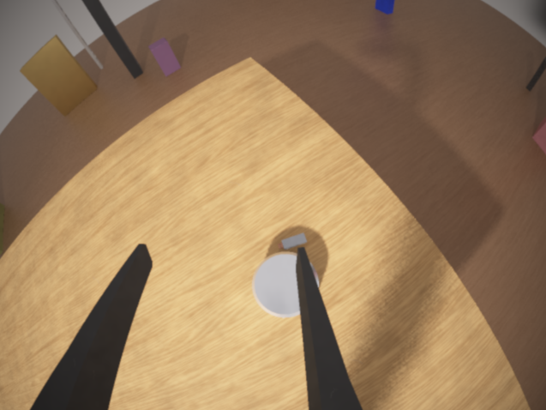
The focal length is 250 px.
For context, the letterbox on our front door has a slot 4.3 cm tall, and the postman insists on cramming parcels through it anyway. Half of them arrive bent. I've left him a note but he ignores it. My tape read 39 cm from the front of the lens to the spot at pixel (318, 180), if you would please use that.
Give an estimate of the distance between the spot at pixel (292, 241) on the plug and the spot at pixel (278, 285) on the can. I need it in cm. It comes to 7.2 centimetres.
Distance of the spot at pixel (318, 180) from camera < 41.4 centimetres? Yes
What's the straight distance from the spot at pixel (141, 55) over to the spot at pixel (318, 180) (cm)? It comes to 262 centimetres.
